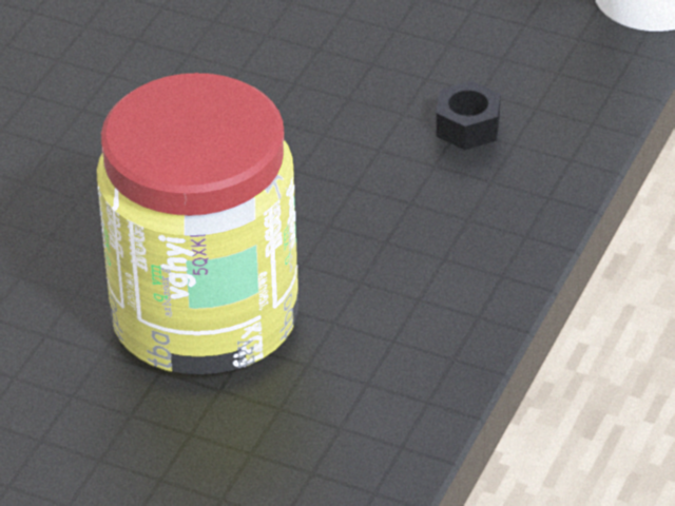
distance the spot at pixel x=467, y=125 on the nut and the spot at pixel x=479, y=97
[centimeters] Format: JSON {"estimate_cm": 2.2}
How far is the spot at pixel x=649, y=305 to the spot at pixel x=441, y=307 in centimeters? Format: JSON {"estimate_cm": 120.6}
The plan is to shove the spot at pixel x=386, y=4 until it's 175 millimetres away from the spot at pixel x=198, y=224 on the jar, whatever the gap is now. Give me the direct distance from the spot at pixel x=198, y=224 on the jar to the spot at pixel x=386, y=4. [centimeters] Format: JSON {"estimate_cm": 25.5}
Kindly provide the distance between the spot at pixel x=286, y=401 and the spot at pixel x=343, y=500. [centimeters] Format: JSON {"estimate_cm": 5.6}
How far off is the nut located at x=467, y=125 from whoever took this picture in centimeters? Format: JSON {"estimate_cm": 122.3}
